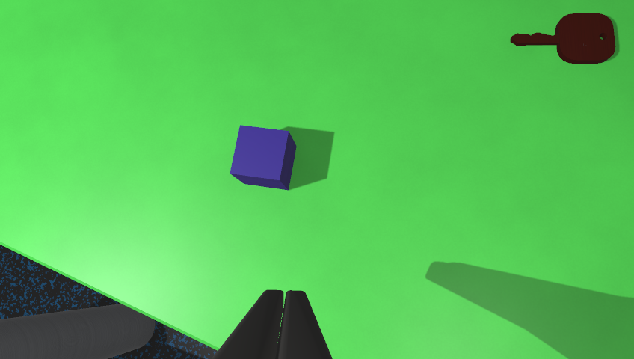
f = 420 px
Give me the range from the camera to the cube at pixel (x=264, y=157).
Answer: around 0.205 m
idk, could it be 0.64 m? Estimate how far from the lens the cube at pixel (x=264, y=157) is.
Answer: around 0.205 m
